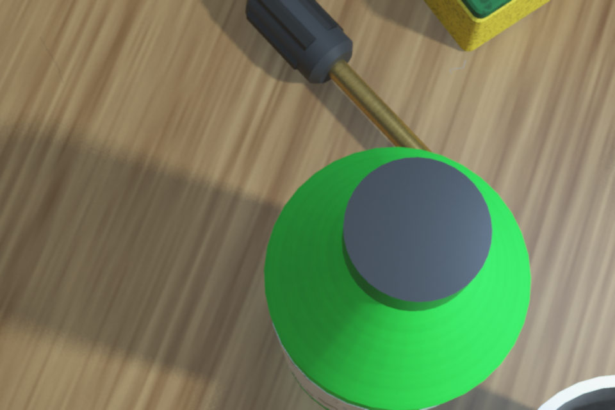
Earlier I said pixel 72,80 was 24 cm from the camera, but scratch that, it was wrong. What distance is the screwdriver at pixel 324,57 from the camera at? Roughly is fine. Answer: About 35 cm.
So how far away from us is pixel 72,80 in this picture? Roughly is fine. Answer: About 38 cm.
